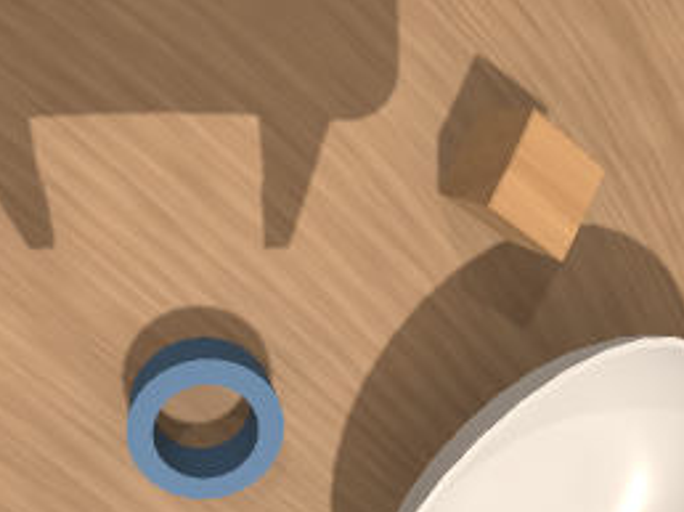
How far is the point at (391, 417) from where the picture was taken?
Approx. 20.4 centimetres.
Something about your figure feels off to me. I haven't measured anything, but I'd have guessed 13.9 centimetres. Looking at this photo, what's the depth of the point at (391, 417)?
Approx. 20.4 centimetres.
